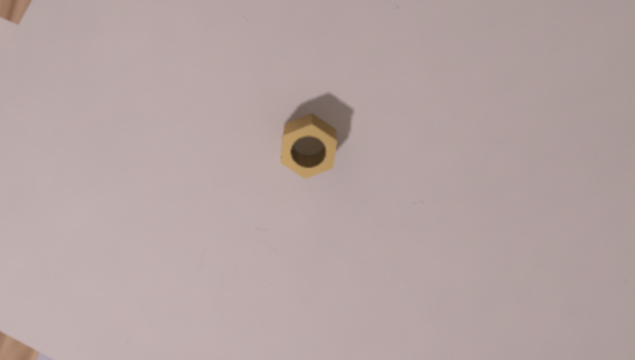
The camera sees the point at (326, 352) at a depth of 0.279m.
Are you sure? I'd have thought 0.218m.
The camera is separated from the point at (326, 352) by 0.279m.
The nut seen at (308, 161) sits 0.237m from the camera.
